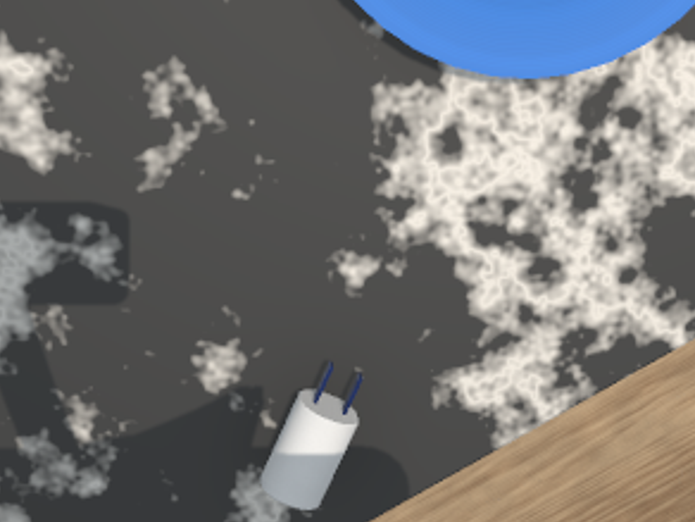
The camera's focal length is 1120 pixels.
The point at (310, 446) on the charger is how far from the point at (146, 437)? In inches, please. about 2.9 inches
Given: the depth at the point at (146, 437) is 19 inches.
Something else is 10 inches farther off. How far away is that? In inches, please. 29 inches
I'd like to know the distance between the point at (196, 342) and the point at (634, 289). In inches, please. about 7.3 inches
